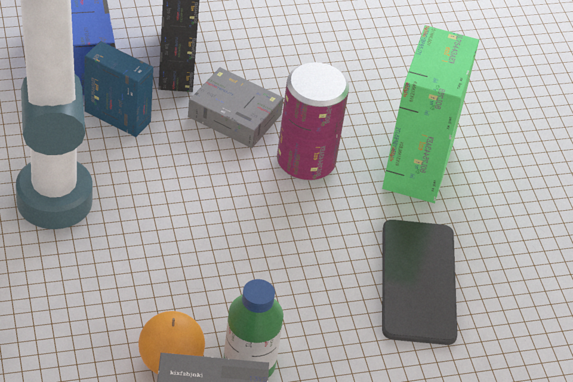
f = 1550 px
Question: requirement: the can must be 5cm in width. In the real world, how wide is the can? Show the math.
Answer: Depth ≈ 165.0 cm
Opposite edges: (281, 117), (342, 125)
Apparent size = √((342 - 281)² + (125 - 117)²) = 62 px
Actual size = depth · apparent size / focal length = 165.0 · 62 / 1550 = 6.6 cm
